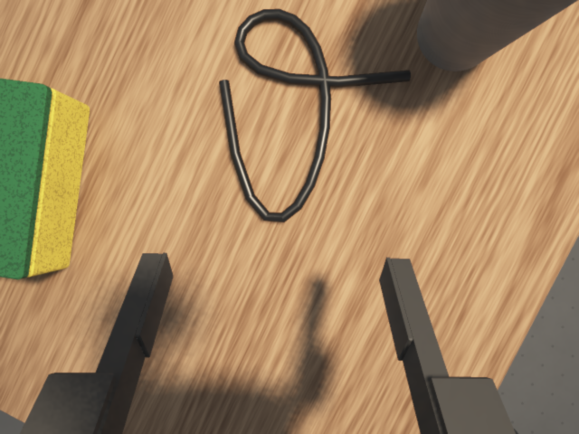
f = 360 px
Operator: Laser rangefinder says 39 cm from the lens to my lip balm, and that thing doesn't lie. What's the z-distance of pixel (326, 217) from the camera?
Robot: 22.5 cm.
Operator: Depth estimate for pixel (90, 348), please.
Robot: 23.5 cm.
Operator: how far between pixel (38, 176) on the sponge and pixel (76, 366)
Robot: 12.5 cm.
